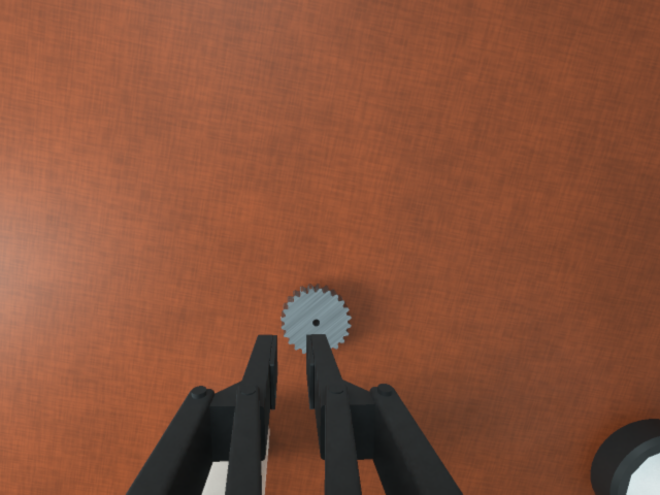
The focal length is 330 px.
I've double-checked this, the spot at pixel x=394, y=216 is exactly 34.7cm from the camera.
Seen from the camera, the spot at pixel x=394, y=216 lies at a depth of 34.7cm.
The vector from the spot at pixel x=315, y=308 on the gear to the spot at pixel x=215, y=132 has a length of 19.9cm.
